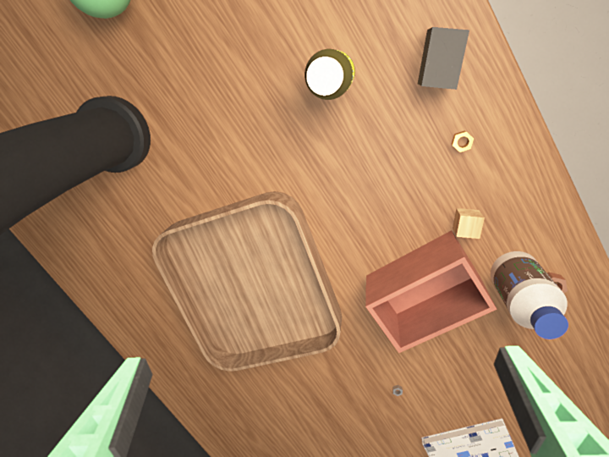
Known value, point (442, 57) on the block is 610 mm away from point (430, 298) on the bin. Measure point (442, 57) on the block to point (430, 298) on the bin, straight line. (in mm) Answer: 610 mm.
